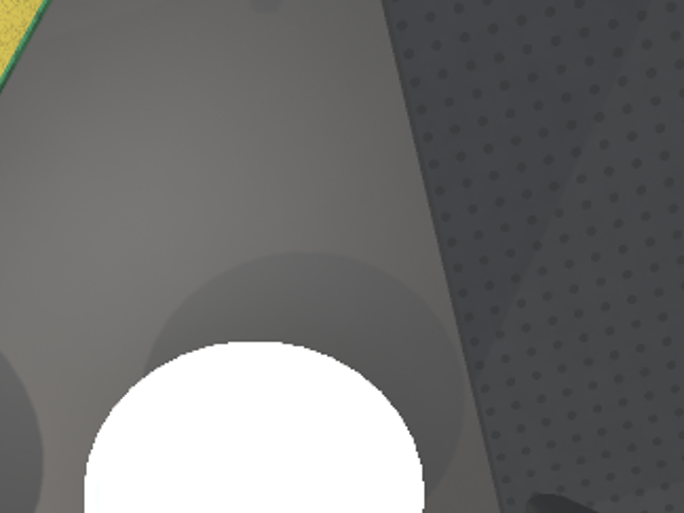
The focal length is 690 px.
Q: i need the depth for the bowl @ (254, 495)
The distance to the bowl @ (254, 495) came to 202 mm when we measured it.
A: I'll go with the given 202 mm.
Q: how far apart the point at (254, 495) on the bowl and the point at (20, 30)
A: Straight line: 144 mm.
